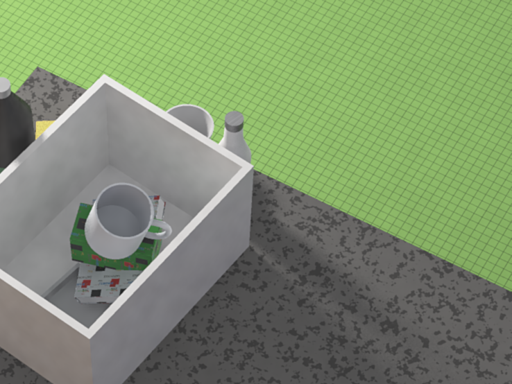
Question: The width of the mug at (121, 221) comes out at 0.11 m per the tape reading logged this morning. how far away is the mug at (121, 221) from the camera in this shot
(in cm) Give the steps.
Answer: Actual size = 11.0 cm (given)
Edges: (86, 236), (152, 204)
Apparent size = sqrt((152 - 86)^2 + (236 - 204)^2) = 73 px
Focal length ≈ 1840 px
Depth = focal length * actual size / apparent size = 1840 * 11.0 / 73 = 277.3 cm
